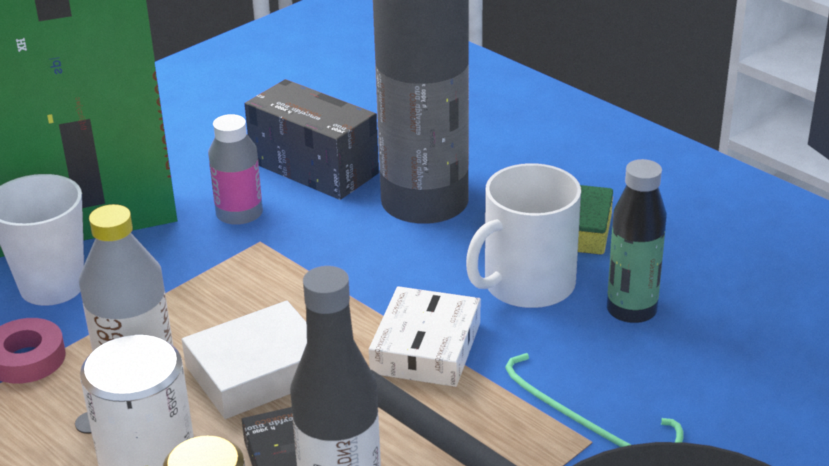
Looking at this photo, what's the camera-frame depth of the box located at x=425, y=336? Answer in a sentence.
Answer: The camera sees the box located at x=425, y=336 at a depth of 1.21m.
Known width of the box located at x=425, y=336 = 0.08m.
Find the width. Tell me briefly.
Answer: The true width of the box located at x=425, y=336 is 0.08m.
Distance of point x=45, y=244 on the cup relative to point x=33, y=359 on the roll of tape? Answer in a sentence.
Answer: The segment joining point x=33, y=359 on the roll of tape and point x=45, y=244 on the cup has a length of 0.11m.
